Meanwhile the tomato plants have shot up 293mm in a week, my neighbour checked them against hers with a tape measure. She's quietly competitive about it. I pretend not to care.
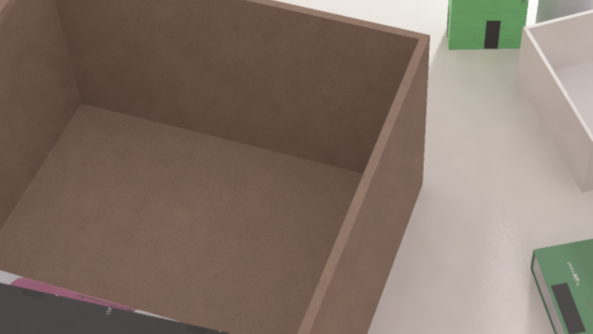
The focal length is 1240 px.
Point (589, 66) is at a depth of 1392mm.
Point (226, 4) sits 1183mm from the camera.
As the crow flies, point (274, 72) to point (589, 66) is 388mm.
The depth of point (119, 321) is 1071mm.
